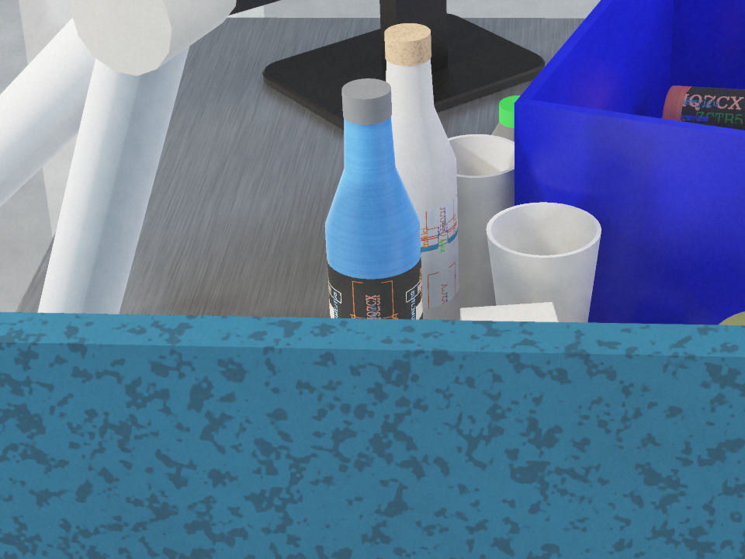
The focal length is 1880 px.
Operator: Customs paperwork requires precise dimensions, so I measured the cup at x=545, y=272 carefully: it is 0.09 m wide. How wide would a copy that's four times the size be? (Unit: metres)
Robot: 0.36 m.
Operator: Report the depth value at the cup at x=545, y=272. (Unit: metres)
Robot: 1.56 m.
